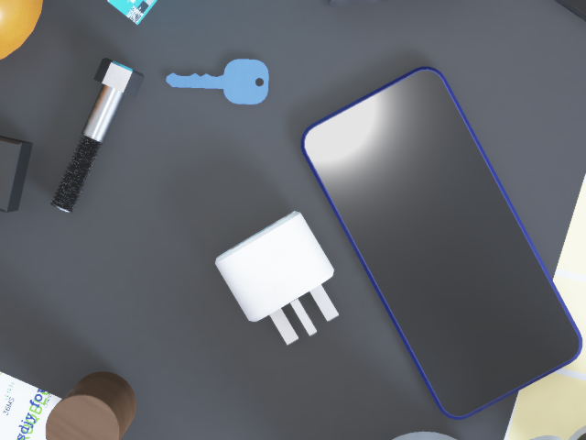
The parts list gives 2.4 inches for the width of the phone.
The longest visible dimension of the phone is 5 inches.
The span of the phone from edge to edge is 2.4 inches.
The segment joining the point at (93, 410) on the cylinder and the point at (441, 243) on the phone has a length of 6 inches.
